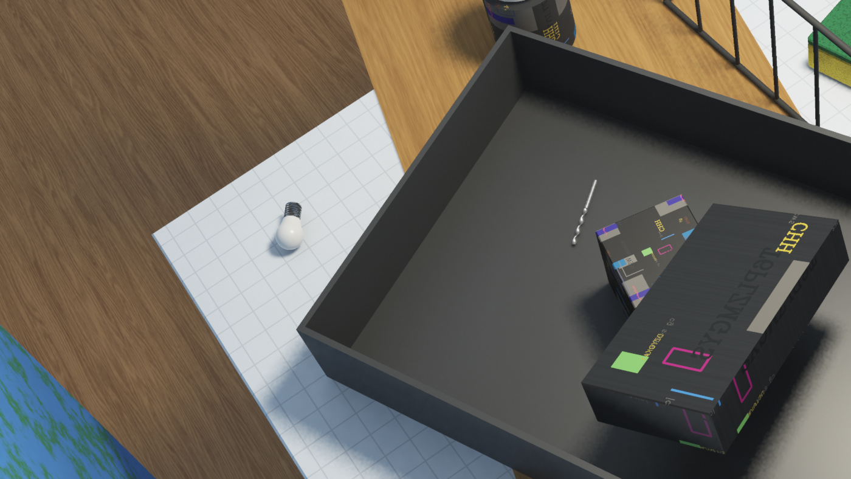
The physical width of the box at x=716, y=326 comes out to 10.1 cm.
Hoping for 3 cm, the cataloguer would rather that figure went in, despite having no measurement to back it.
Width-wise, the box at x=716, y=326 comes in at 10.1 cm.
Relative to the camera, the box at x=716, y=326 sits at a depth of 89.4 cm.
